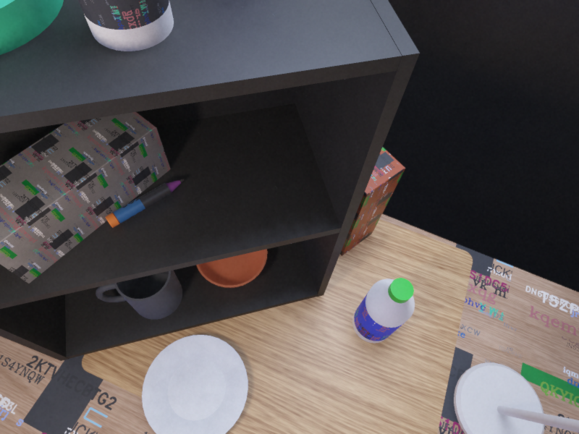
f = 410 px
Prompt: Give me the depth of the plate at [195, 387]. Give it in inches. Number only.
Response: 24.1

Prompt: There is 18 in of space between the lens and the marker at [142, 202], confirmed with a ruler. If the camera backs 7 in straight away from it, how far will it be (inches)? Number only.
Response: 25

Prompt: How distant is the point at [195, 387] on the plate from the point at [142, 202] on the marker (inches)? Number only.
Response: 12.1

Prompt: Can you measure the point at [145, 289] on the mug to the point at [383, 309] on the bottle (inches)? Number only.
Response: 14.8

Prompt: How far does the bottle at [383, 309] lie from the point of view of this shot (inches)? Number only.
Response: 21.6

